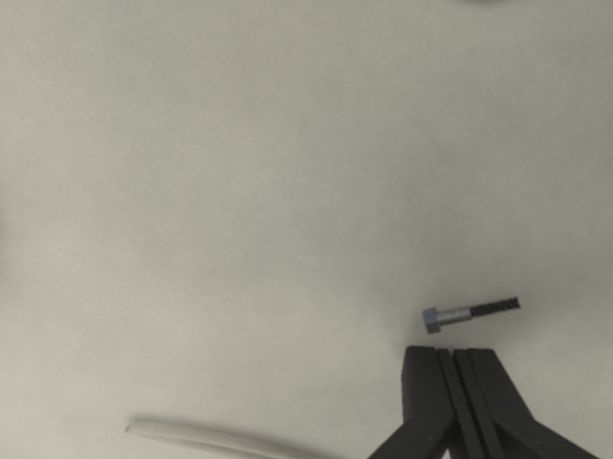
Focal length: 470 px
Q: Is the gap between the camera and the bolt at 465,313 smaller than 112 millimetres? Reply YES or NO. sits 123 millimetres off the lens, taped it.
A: NO
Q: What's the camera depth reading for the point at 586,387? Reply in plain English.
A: The depth is 134 millimetres.
